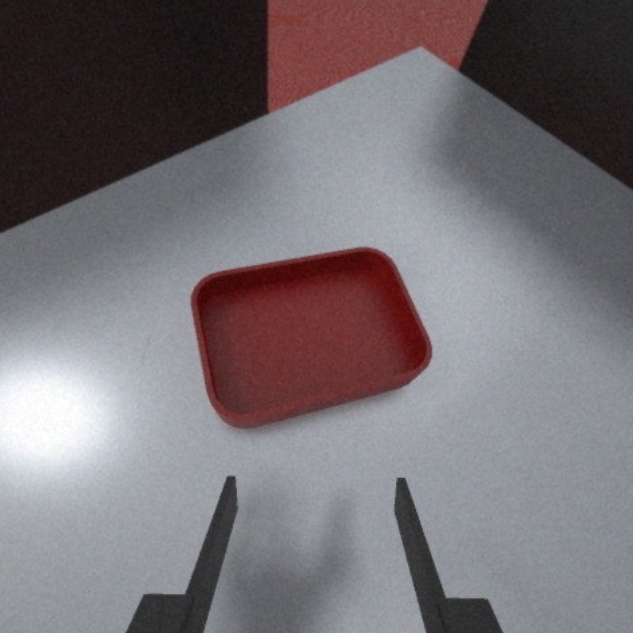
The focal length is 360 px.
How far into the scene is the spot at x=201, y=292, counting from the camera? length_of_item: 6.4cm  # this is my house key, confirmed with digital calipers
~23.8cm.
